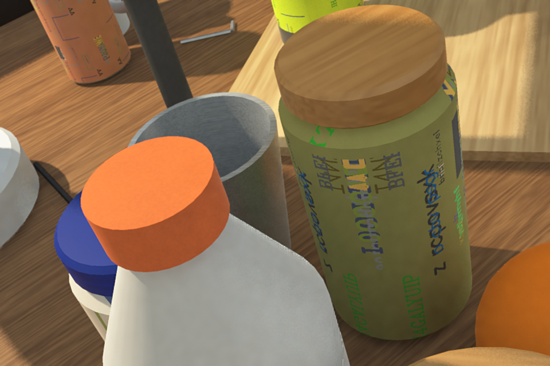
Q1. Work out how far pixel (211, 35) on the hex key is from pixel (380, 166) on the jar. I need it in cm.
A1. 35.5 cm or so.

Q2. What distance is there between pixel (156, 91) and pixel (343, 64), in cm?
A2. Around 30.7 cm.

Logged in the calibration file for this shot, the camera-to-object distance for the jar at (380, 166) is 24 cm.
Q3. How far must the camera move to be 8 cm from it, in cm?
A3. Going by the figure you gave, it's 16 cm.

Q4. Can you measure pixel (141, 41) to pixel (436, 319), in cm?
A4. I get 22 cm.

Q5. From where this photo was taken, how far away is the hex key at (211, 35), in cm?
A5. 56.6 cm.

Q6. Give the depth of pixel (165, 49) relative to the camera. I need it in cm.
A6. 39.5 cm from the camera.

